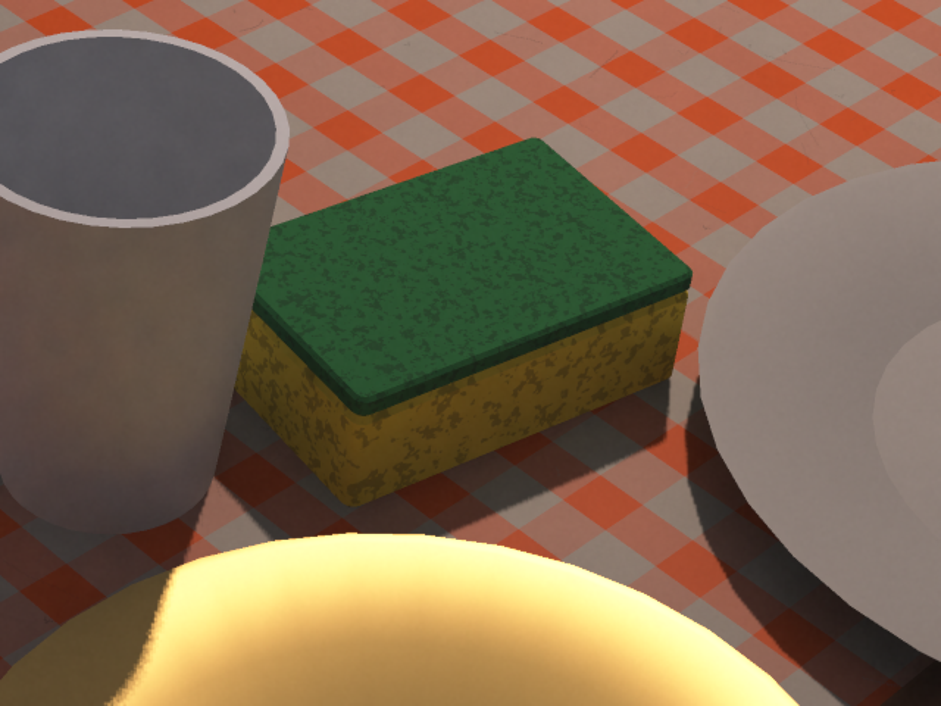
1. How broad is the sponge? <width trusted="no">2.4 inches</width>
About 3 inches
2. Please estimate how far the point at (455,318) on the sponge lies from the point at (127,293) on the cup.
About 4.1 inches
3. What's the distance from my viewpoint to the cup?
About 23.5 inches
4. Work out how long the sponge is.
About 4.4 inches
